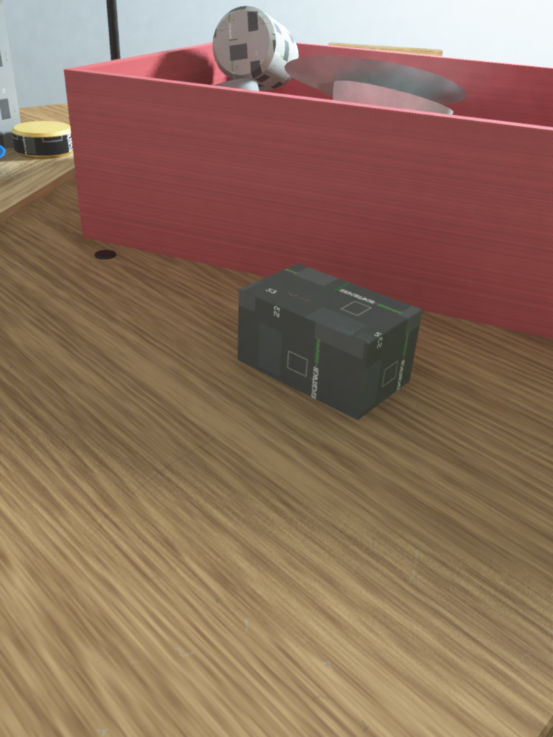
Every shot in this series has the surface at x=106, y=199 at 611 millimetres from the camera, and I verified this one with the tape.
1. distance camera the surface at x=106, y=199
611 millimetres
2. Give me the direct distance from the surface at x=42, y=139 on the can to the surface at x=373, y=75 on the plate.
424 millimetres
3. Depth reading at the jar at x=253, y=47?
696 millimetres
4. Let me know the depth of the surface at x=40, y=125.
848 millimetres
